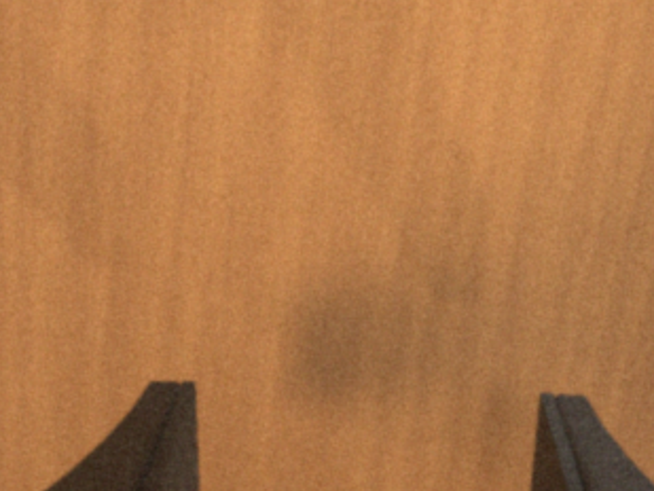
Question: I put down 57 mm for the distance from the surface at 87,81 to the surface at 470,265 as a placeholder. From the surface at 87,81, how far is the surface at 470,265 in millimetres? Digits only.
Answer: 50

